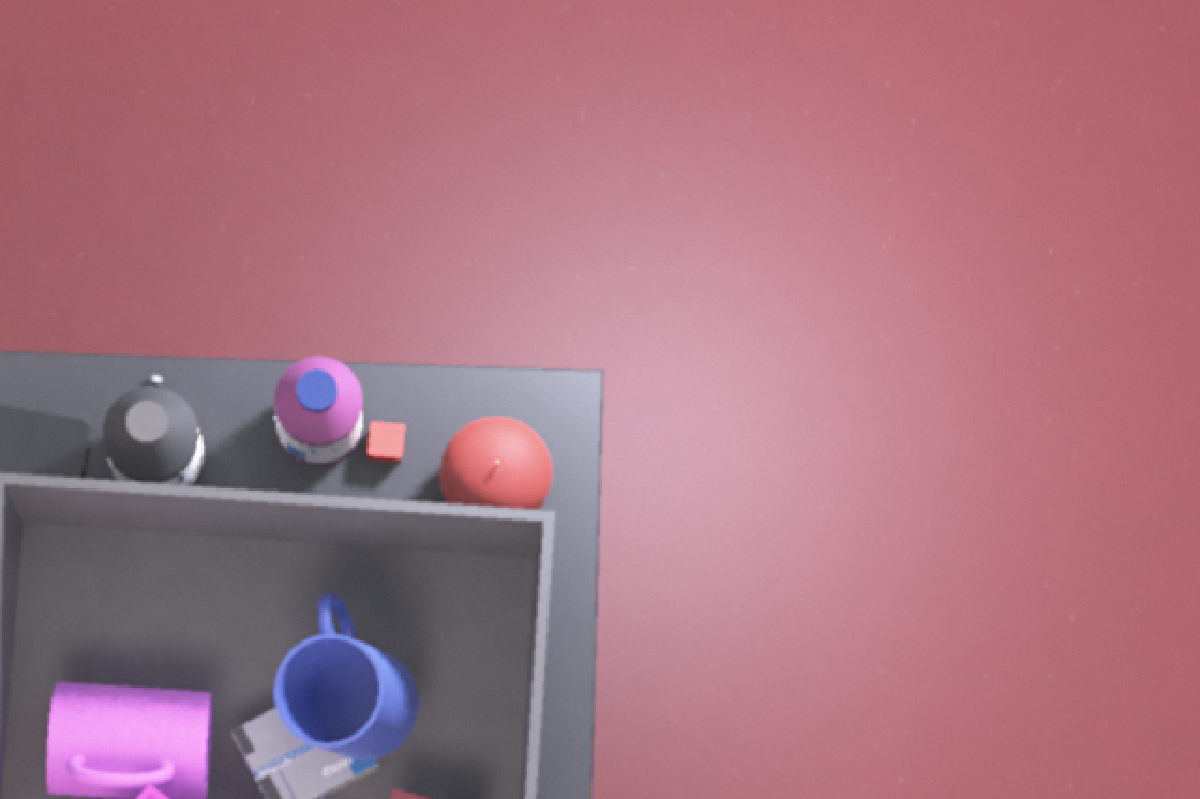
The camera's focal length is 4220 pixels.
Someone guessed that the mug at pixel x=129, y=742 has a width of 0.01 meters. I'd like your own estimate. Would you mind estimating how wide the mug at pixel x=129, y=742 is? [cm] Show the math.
Depth ≈ 308.3 cm
Endpoints: (125, 798), (133, 687)
Span in the image = √((133 − 125)² + (798 − 687)²) = 111 px
True span = depth × span in the image ÷ focal length = 308.3 × 111 ÷ 4220 = 8.1 cm
